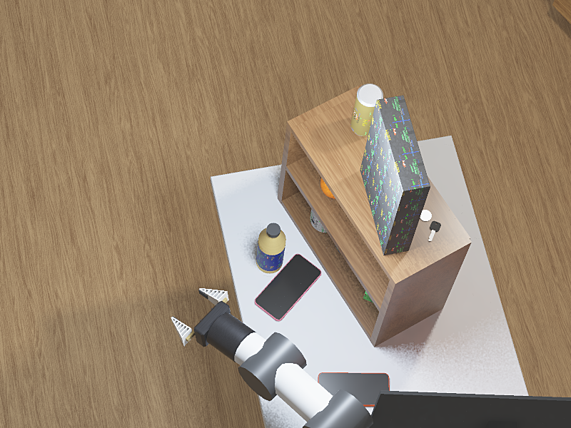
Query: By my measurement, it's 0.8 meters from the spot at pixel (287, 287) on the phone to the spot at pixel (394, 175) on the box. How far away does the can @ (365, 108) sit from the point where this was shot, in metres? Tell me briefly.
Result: Depth: 3.67 meters.
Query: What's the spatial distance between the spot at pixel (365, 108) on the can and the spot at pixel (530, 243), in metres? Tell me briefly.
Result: 1.71 meters
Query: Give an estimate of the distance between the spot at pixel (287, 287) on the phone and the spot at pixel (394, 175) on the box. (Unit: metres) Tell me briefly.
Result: 0.8 meters, going by the figure you gave.
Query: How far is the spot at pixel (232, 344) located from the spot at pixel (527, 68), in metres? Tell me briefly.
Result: It comes to 2.24 meters.
